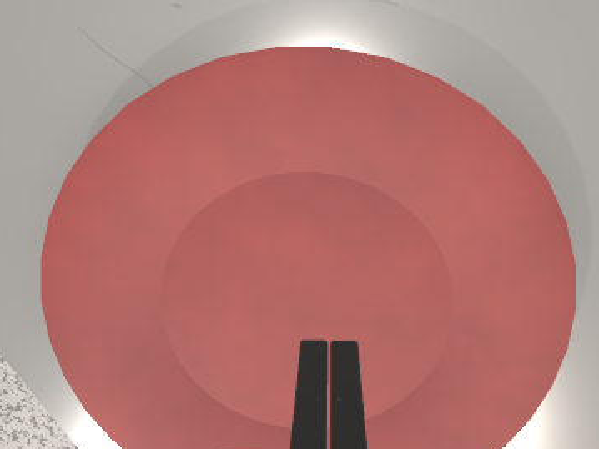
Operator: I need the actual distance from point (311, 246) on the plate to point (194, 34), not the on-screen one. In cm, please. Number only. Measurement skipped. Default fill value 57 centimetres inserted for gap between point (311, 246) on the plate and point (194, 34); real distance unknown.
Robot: 10.8
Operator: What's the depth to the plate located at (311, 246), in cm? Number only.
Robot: 22.1
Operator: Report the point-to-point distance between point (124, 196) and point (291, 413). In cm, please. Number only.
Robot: 14.6
